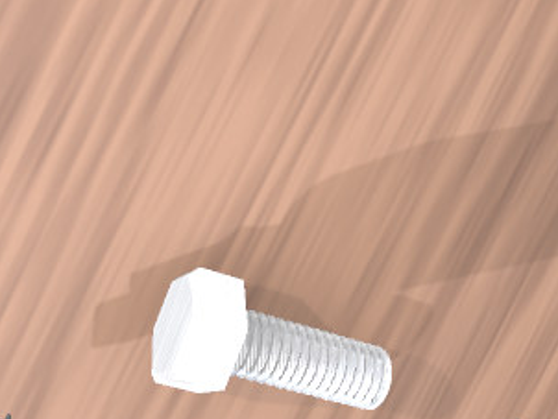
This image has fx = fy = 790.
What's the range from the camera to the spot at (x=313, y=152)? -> It's roughly 199 mm from the lens.
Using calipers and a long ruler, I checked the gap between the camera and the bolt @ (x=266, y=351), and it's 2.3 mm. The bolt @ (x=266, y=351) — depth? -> That 2.3 mm doesn't fit this picture. I'd estimate 186 mm.
